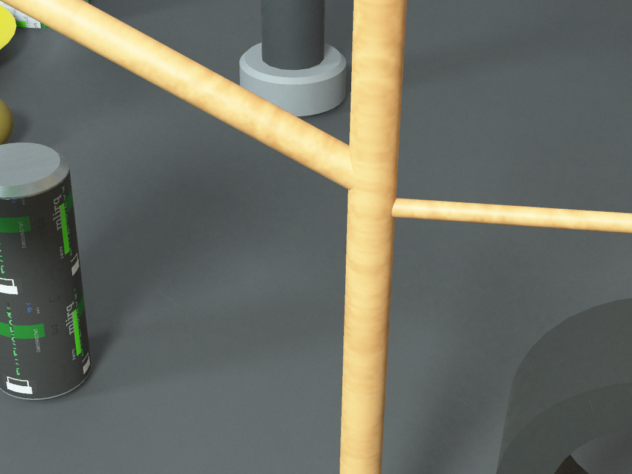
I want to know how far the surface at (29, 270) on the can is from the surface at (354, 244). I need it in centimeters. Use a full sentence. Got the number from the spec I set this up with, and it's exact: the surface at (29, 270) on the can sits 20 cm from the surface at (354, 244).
Taking depth into account, the surface at (29, 270) on the can and the surface at (354, 244) are 20cm apart.
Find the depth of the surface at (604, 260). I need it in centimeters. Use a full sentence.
Seen from the camera, the surface at (604, 260) lies at a depth of 65.6cm.
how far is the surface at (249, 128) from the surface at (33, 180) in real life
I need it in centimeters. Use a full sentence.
The segment joining the surface at (33, 180) and the surface at (249, 128) has a length of 17.7cm.
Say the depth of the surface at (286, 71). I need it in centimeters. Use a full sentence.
The camera is separated from the surface at (286, 71) by 78.7cm.
